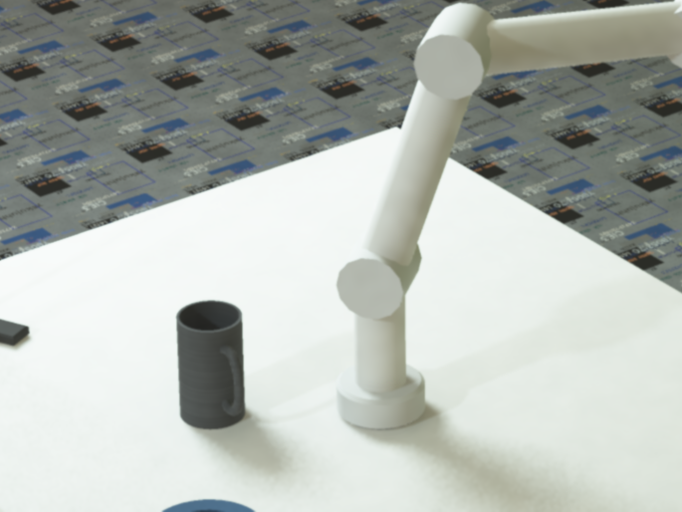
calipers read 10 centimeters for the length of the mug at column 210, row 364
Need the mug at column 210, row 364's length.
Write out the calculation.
Real span: about 10.0 cm (given)
Answer: 10.0 cm
